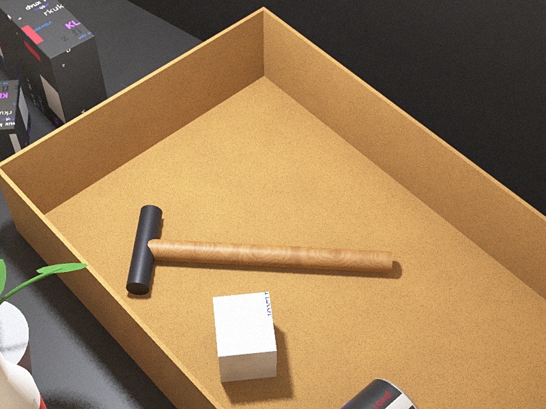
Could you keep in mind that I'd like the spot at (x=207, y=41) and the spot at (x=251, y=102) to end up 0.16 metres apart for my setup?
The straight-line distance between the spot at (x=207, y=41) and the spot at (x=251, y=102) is 0.129 metres.
